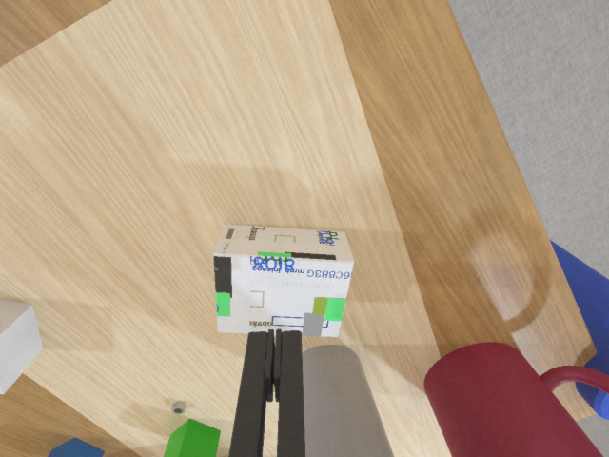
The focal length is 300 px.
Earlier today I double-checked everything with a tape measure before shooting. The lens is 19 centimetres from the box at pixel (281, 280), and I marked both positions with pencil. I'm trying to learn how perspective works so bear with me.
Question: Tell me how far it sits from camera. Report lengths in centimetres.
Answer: That's given as 19 centimetres.

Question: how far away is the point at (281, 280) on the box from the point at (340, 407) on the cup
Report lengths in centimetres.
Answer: 11.1 centimetres

